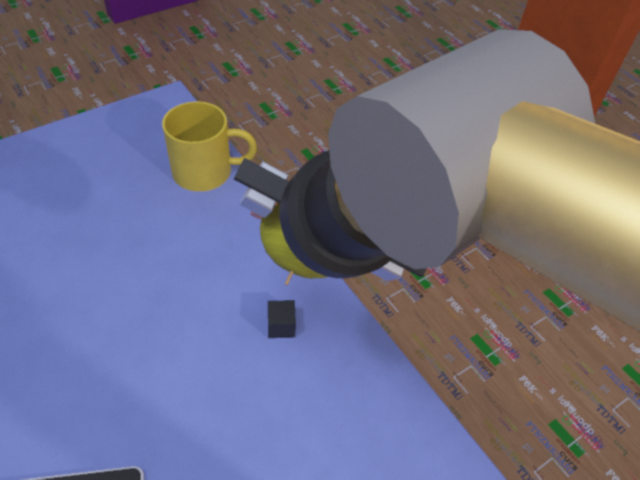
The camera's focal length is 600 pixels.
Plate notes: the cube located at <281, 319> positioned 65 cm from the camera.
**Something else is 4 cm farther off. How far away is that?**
69 cm

